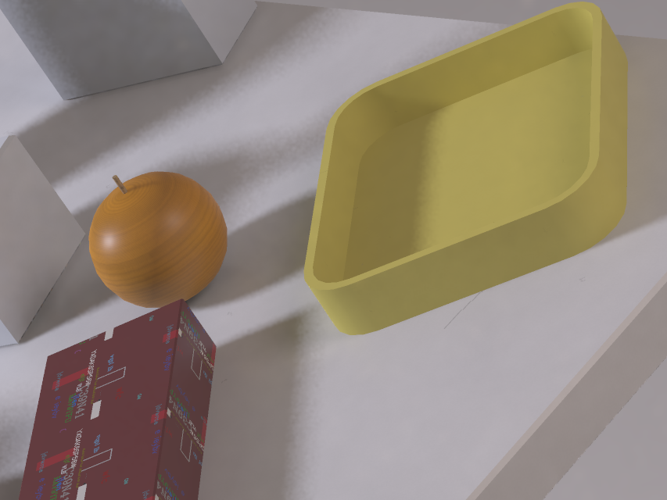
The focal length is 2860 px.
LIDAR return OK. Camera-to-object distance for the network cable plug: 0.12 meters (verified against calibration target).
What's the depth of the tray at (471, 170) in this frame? It's roughly 1.35 meters from the lens.
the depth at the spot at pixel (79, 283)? I'd say 1.46 meters.
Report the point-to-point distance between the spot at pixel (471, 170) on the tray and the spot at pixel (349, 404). Around 0.15 meters, point to point.
